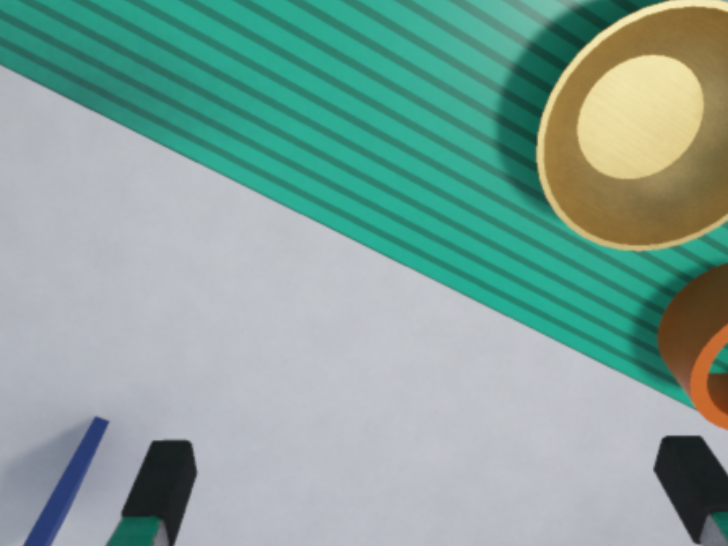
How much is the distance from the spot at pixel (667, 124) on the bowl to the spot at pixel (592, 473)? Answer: 1.575 m
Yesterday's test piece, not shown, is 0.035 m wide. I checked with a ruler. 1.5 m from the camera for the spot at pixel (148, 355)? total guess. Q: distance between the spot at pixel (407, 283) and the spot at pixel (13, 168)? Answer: 0.861 m
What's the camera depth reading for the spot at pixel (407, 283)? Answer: 1.446 m
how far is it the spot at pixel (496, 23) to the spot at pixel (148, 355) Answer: 1.388 m
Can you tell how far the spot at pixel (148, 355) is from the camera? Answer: 1.54 m
